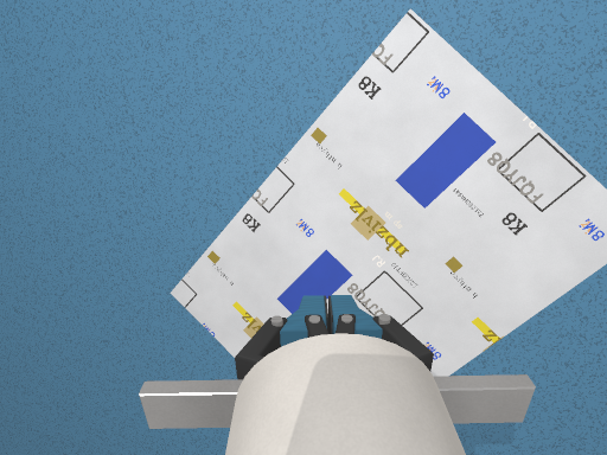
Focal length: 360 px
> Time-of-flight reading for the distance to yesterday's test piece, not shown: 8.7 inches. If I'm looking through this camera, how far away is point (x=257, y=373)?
4.2 inches
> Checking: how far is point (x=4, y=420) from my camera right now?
17 inches
